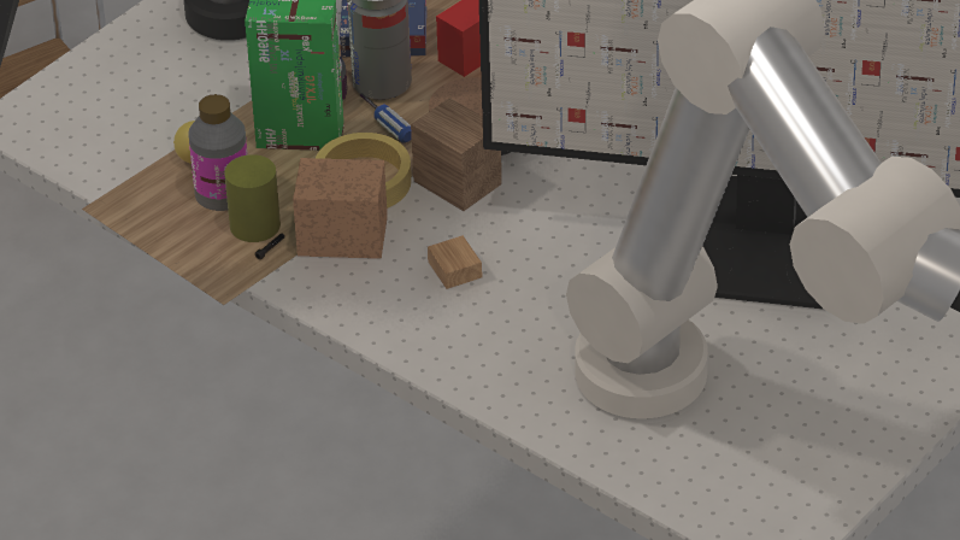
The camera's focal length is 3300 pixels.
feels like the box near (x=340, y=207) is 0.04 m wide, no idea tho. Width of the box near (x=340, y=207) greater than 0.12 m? No.
